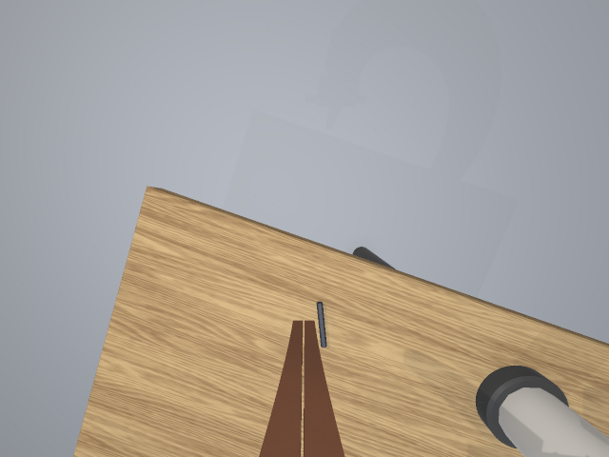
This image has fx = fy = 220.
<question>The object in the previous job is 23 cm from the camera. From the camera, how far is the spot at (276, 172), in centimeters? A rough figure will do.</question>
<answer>111 cm.</answer>
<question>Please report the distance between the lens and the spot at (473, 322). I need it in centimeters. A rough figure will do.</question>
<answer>26 cm.</answer>
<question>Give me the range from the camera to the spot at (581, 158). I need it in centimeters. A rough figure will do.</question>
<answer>105 cm.</answer>
